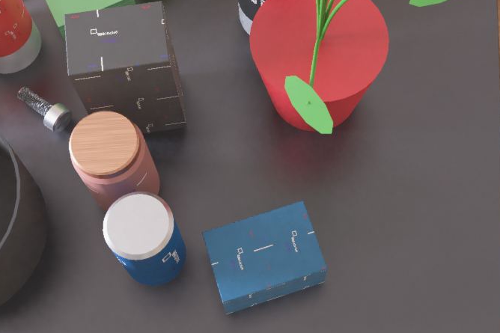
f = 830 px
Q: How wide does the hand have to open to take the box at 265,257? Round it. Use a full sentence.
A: Measured across, the box at 265,257 comes to 11 centimeters.
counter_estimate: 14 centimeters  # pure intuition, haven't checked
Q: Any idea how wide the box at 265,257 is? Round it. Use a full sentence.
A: The box at 265,257 has a width of 11 centimeters.
